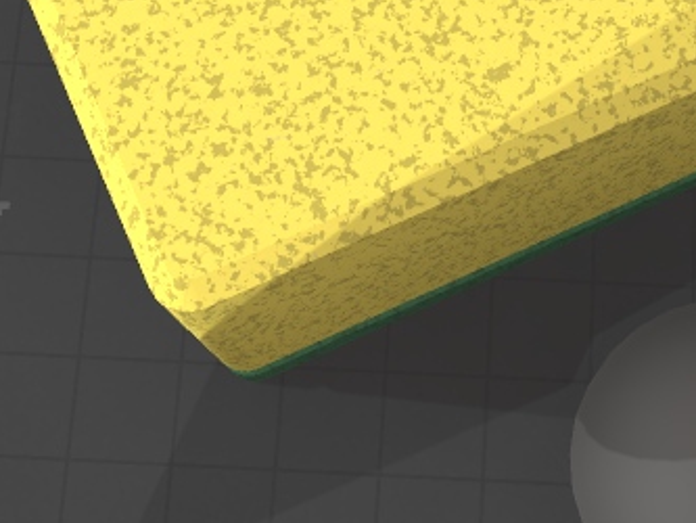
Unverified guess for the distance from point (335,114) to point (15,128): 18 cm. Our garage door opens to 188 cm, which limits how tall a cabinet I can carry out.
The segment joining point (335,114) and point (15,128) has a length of 5.7 cm.
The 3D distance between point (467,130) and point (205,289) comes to 2.4 cm.
